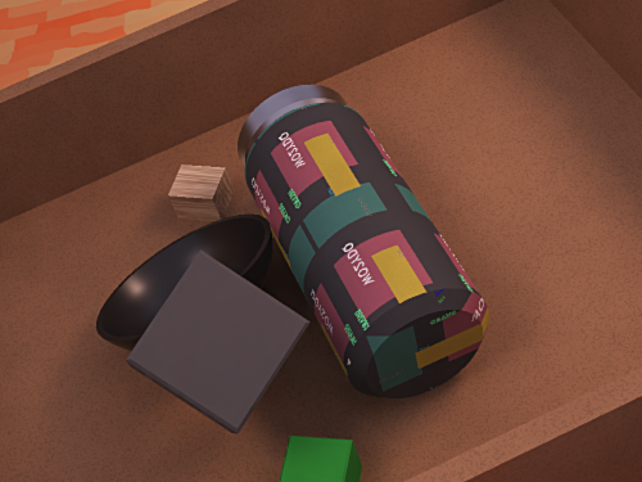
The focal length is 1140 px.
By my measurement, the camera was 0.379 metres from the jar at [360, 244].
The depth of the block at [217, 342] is 0.345 metres.
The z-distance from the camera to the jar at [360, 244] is 0.379 metres.
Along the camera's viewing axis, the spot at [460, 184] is 0.456 metres out.
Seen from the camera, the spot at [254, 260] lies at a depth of 0.398 metres.
